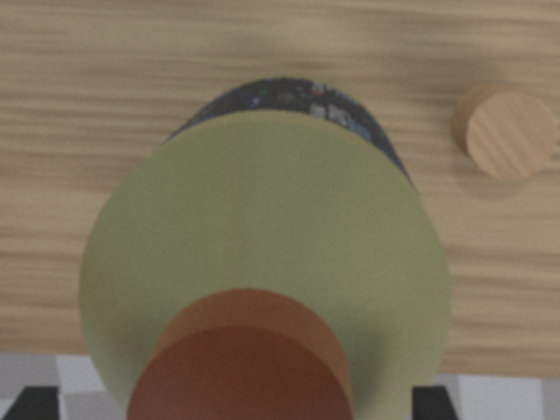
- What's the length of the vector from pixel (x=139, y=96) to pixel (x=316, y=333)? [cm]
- 14.6 centimetres
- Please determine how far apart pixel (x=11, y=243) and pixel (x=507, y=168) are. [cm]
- 15.6 centimetres
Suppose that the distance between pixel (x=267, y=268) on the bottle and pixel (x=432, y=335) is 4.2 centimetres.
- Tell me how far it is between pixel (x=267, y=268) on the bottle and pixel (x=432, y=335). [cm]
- 4.2 centimetres
